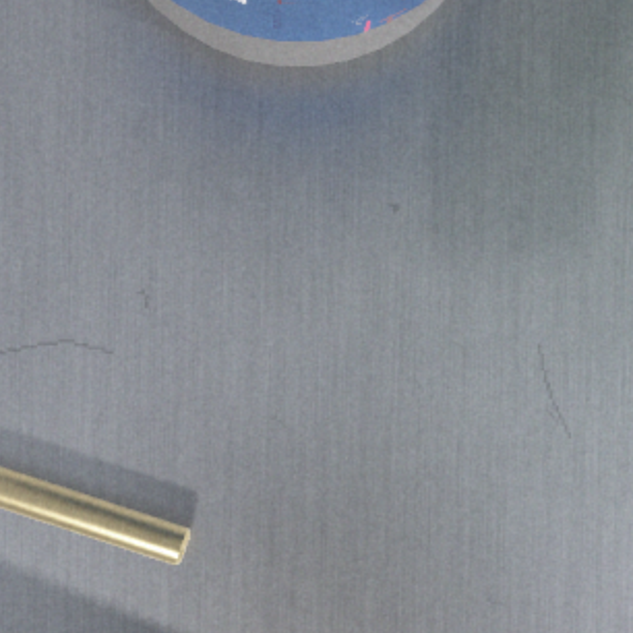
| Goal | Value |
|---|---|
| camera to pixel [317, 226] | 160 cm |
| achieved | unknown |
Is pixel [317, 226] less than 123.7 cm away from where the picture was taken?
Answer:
Yes.
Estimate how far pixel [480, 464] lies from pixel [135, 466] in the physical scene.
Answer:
6.1 cm.
